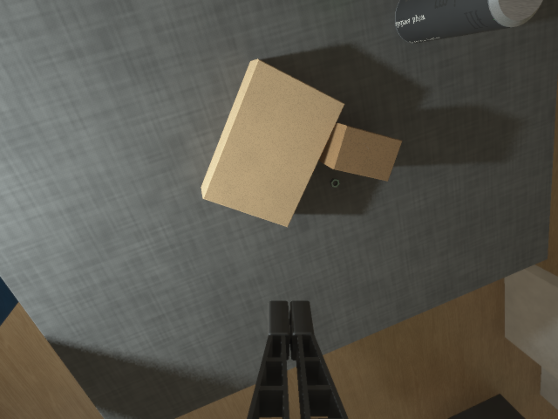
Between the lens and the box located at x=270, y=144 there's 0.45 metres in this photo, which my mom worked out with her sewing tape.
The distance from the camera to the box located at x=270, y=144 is 0.45 metres.
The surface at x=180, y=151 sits 0.479 metres from the camera.
